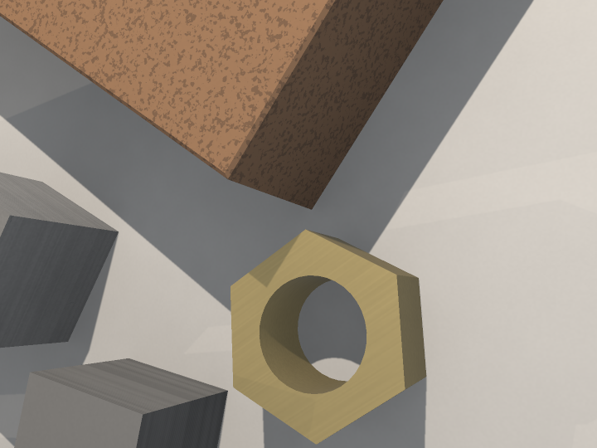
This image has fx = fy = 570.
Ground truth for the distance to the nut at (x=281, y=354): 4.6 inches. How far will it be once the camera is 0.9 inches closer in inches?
3.7
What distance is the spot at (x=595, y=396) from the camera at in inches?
4
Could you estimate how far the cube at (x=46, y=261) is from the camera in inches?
5.4
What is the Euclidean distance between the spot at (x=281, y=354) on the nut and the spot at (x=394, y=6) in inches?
2.8
